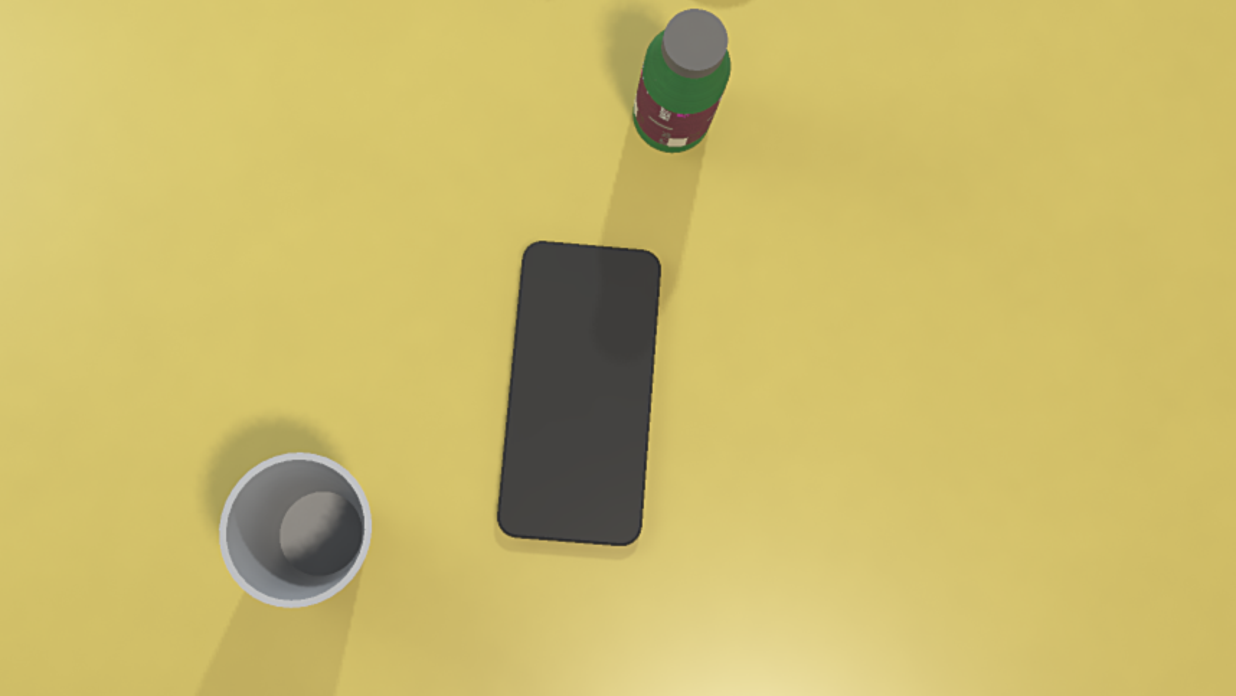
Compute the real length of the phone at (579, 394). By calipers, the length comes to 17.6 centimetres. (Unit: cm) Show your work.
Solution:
True span = 17.6 cm, as given
Answer: 17.6 cm
